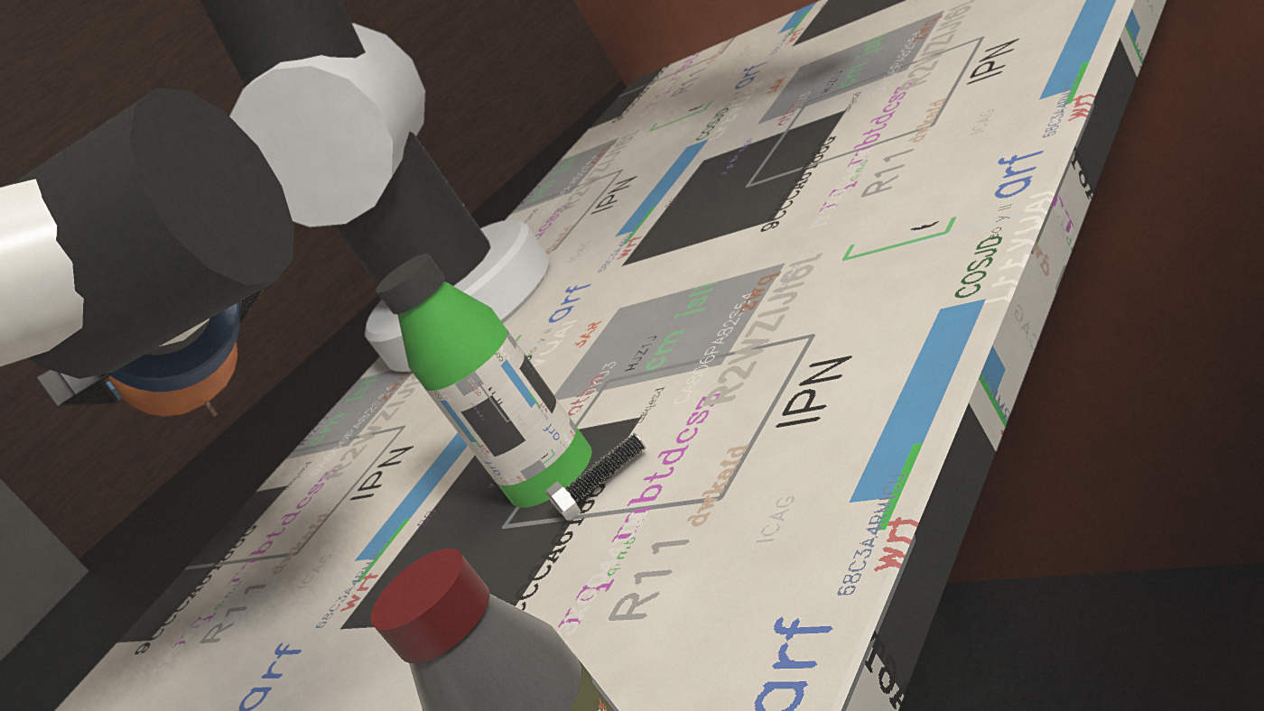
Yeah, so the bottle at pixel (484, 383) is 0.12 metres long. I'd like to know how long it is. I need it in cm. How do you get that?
Real span = 12.0 cm (your figure)
So the length is 12.0 cm.
